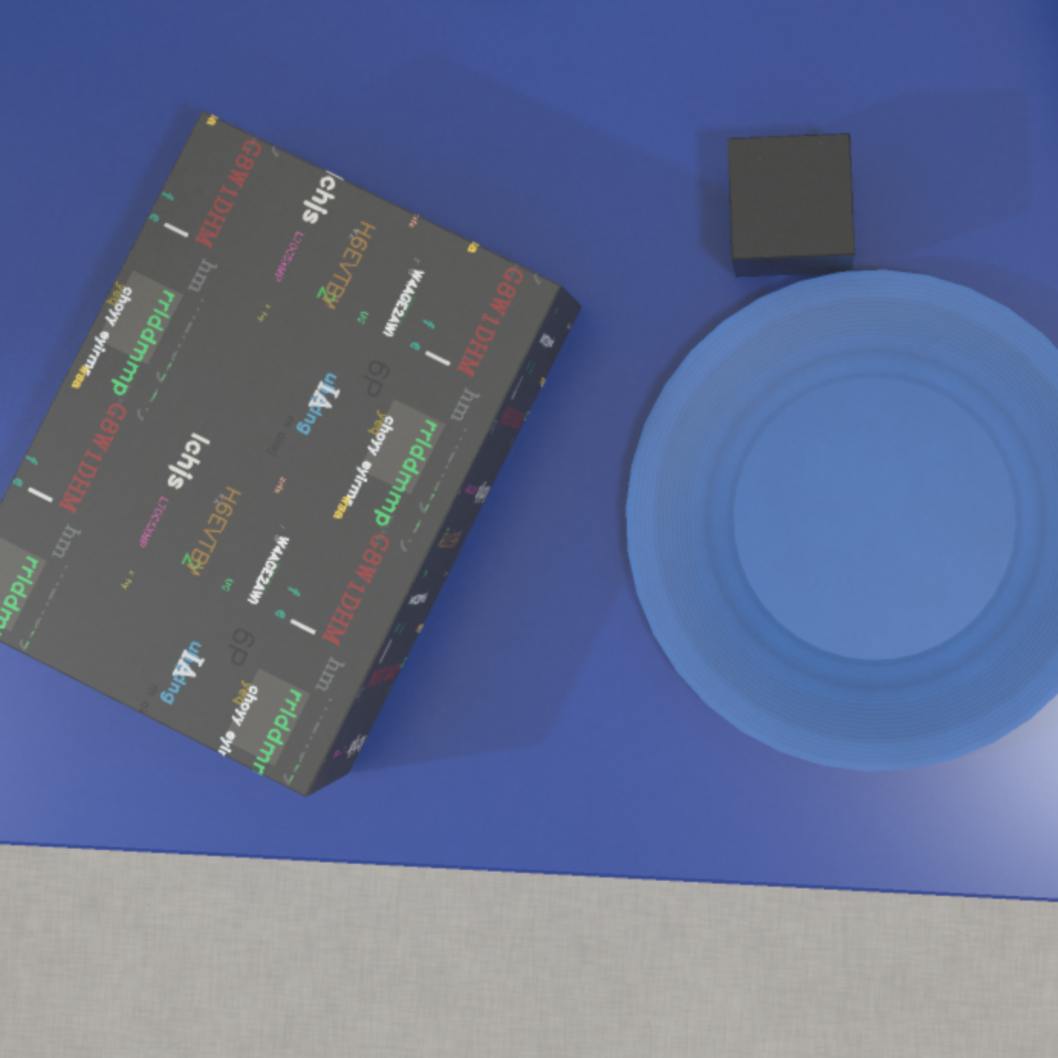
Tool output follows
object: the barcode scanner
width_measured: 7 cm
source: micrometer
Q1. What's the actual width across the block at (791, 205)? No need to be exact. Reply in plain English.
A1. About 5 cm.

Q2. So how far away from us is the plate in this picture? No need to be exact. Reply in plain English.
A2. Maybe 74 cm.

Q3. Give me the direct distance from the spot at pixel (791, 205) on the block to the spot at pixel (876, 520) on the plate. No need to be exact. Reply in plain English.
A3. Looks like 14 cm.

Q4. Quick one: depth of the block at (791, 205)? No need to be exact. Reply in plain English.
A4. Roughly 71 cm from the viewpoint.

